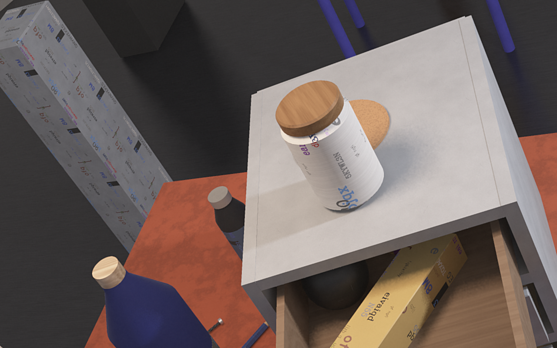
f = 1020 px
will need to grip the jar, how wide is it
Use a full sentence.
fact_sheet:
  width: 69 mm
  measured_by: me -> The jar has a width of 69 mm.
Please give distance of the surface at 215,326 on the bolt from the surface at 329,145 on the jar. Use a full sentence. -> The straight-line distance between the surface at 215,326 on the bolt and the surface at 329,145 on the jar is 531 mm.
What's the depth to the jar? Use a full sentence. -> The distance from the camera to the jar is 937 mm.
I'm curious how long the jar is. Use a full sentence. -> The longest visible dimension of the jar is 129 mm.
